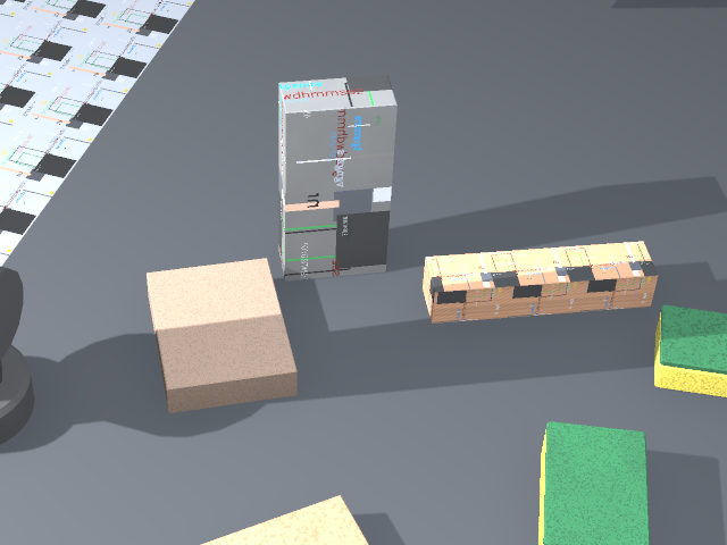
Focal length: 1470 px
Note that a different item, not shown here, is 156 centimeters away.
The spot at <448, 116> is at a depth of 139 centimeters.
